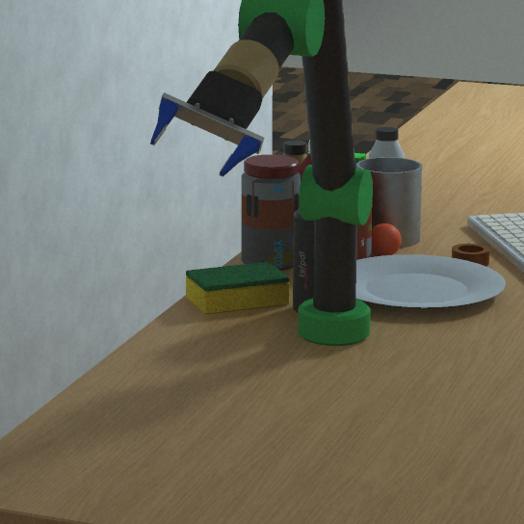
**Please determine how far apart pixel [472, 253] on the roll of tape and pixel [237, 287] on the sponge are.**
0.34 m

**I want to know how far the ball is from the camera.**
2.57 m

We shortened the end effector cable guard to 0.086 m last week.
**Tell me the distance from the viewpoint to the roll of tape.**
2.54 m

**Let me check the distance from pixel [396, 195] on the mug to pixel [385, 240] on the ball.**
0.07 m

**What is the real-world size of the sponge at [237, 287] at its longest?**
0.12 m

